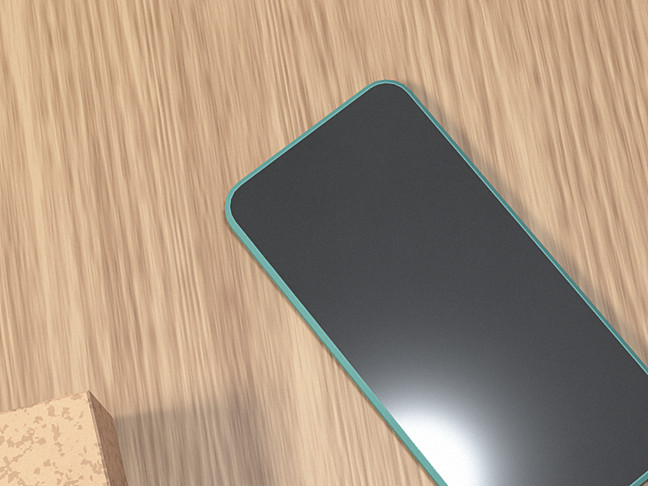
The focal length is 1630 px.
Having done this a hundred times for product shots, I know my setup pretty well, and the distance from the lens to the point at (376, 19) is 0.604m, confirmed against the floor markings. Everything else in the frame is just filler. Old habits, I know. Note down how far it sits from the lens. 0.604m
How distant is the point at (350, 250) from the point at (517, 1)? 0.117m
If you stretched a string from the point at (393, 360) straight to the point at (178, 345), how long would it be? 0.076m
